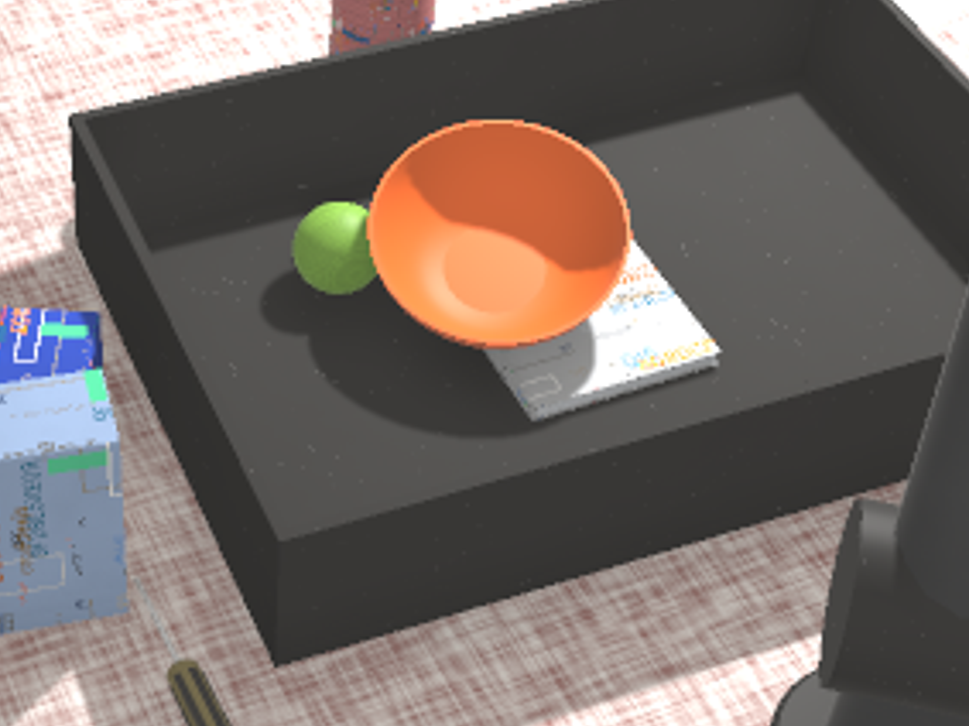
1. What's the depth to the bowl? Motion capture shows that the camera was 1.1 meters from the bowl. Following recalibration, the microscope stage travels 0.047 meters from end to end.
You said it's 1.1 meters.
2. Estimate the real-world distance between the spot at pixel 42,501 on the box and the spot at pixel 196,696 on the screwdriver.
I get 0.1 meters.
